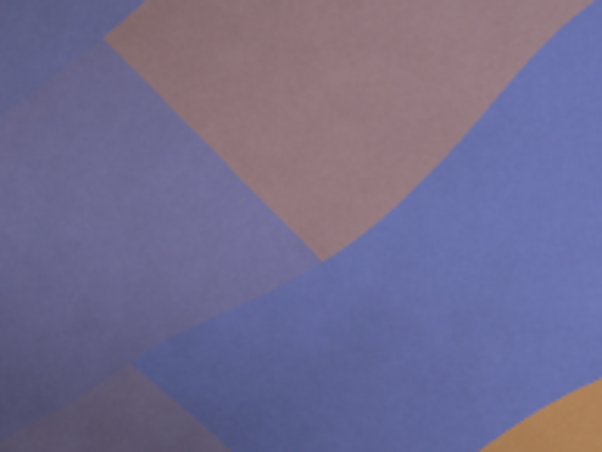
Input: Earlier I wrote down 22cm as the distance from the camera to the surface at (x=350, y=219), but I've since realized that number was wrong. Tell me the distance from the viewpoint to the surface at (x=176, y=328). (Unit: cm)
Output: Along the camera's viewing axis, the surface at (x=176, y=328) is 19.7cm out.
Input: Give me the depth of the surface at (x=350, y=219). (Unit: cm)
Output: In camera coordinates, the surface at (x=350, y=219) has a depth of 18cm.
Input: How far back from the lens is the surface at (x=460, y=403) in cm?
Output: The camera sees the surface at (x=460, y=403) at a depth of 18.9cm.
